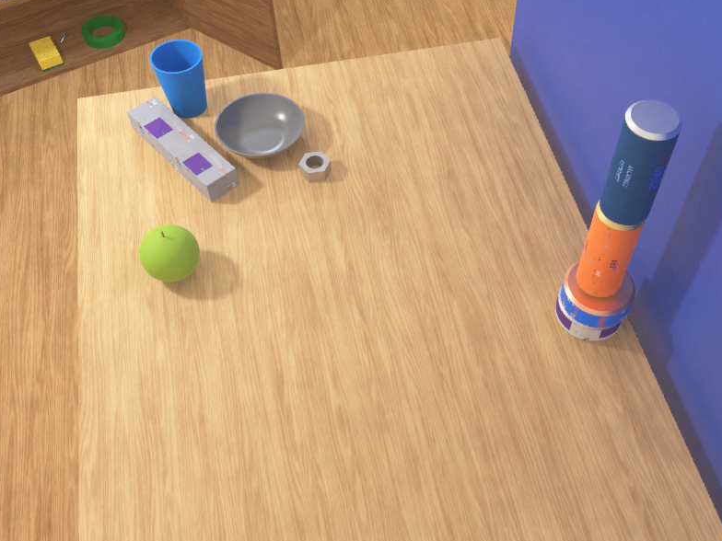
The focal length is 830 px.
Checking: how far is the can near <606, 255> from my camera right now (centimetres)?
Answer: roughly 90.9 cm
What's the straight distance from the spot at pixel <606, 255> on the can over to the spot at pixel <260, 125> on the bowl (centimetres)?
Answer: roughly 57.6 cm
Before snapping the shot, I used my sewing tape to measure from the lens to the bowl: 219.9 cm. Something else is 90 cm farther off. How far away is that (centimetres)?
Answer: 309.9 cm
